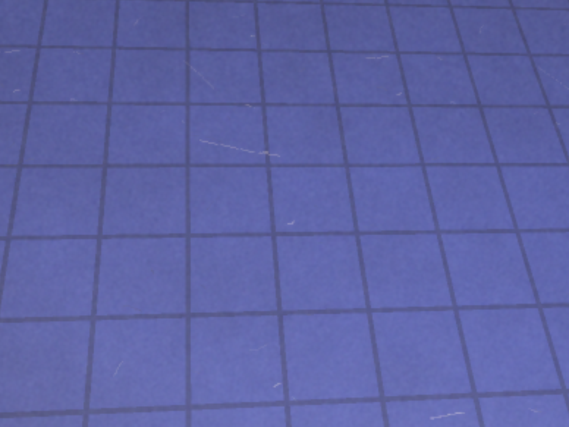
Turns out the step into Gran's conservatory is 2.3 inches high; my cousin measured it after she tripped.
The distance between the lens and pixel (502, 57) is 21.1 inches.
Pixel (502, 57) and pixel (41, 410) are 16.5 inches apart.
